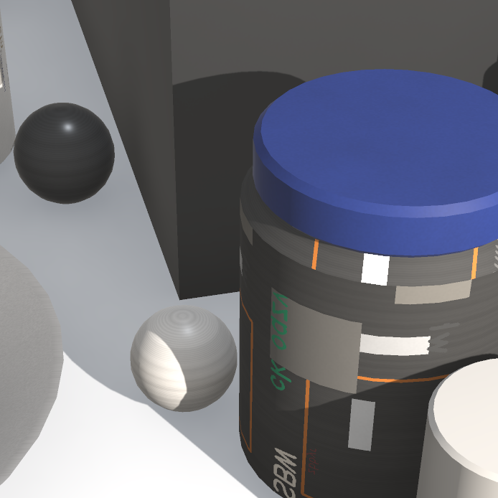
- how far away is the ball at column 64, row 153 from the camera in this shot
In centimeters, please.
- 48.1 cm
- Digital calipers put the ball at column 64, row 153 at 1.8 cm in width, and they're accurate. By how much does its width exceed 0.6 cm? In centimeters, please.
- 1.2 cm
